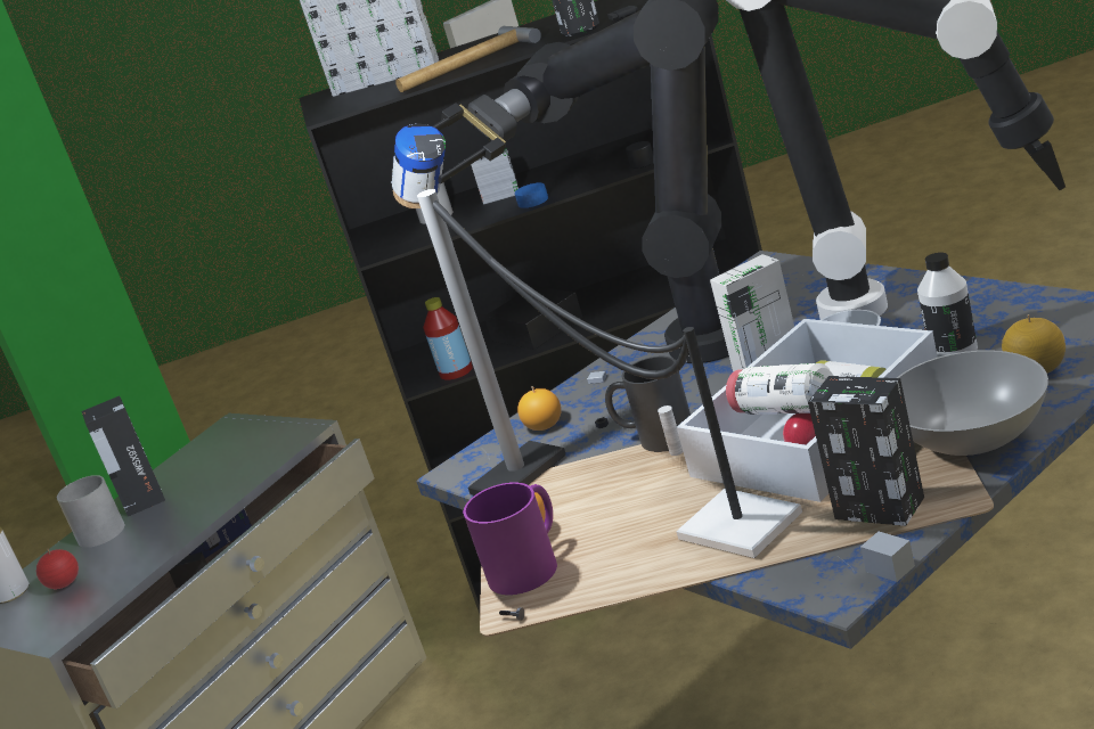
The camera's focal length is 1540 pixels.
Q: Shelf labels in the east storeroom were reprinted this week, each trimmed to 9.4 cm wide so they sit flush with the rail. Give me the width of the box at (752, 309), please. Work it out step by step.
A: Distance ≈ 212.7 cm
Endpoints: (720, 320), (788, 303)
Span in the image = sqrt((788 - 720)^2 + (320 - 303)^2) = 70 px
Actual span = distance * span in the image / focal length = 212.7 * 70 / 1540 = 9.7 cm
